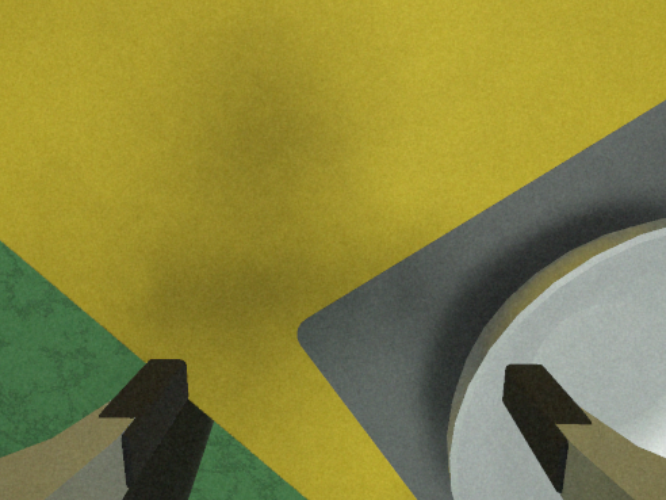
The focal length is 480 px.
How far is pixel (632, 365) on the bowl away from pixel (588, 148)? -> 4.8 in
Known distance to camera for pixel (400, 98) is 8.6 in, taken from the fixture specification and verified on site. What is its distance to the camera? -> 8.6 in
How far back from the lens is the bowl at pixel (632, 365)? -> 10.1 in
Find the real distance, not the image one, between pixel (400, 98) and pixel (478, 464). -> 7.3 in
